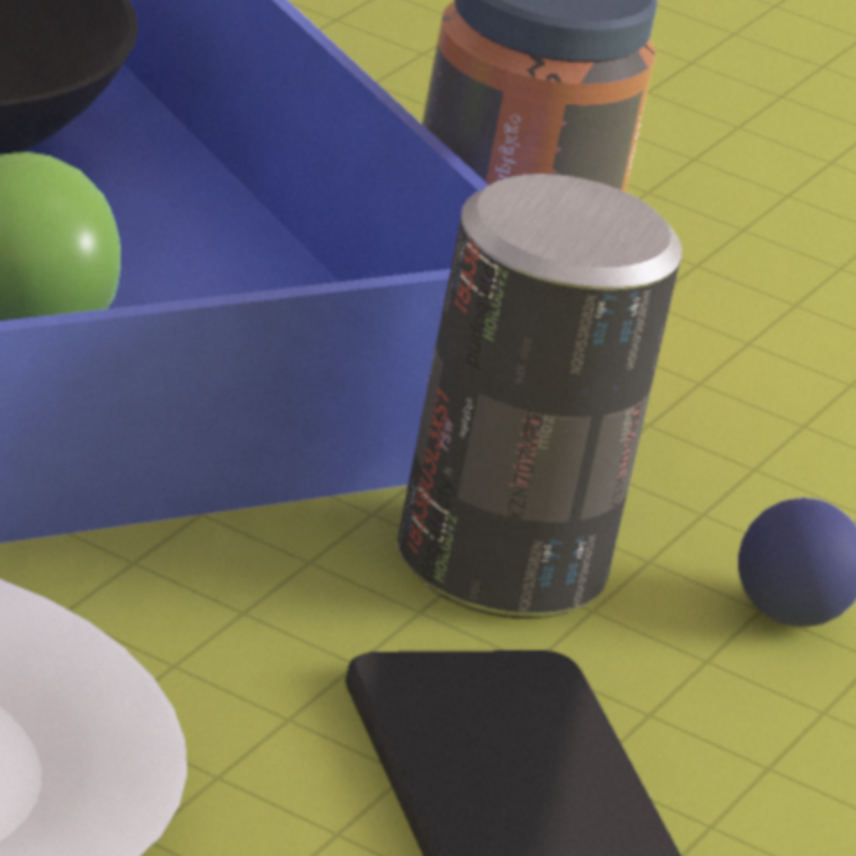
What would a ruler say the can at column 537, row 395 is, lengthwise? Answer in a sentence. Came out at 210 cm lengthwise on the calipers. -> 210 cm can't be right. It looks like about 13 cm.
